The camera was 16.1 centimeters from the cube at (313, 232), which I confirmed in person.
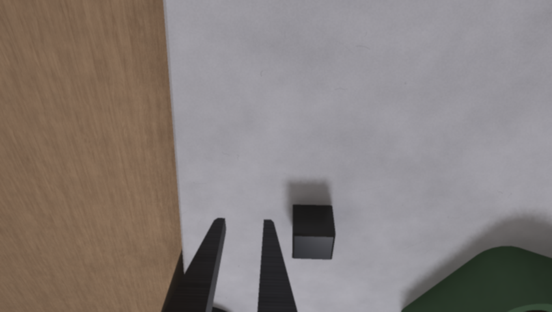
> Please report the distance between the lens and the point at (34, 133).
The depth is 111.3 centimeters.
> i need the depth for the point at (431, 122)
14.1 centimeters.
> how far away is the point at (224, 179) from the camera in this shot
The depth is 16.8 centimeters.
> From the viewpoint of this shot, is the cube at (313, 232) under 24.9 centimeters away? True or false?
true
